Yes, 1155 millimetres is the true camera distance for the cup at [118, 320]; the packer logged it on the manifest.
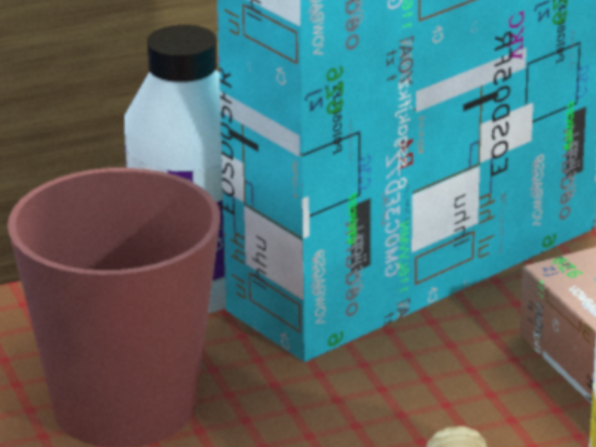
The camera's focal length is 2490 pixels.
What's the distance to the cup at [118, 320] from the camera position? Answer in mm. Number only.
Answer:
1155
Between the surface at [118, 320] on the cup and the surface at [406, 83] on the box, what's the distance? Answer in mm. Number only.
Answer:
196
